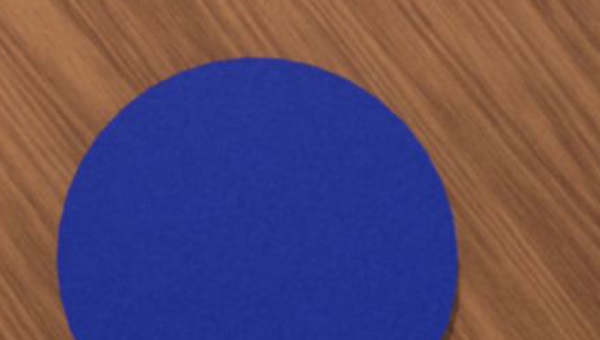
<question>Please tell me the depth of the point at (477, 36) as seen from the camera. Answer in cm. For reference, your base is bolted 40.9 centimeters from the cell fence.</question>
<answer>About 18.1 centimeters.</answer>
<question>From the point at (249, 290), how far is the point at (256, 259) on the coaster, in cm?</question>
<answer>About 0.7 centimeters.</answer>
